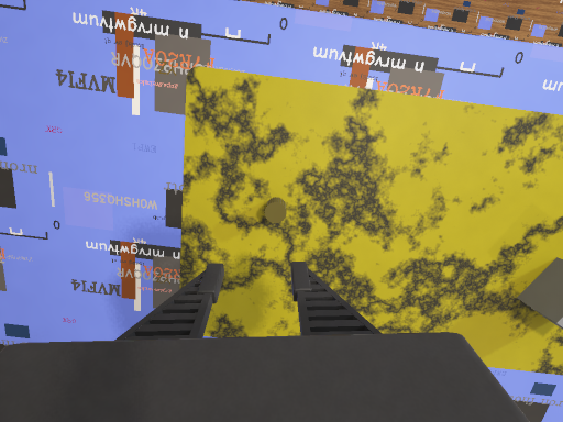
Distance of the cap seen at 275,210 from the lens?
22.5 centimeters or so.
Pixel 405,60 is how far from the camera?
That's 22 centimeters.
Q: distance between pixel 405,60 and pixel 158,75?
I get 21.8 centimeters.
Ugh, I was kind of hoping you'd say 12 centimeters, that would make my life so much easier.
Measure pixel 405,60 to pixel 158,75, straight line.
They're about 21.8 centimeters apart.
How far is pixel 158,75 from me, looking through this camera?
22.4 centimeters from the camera.
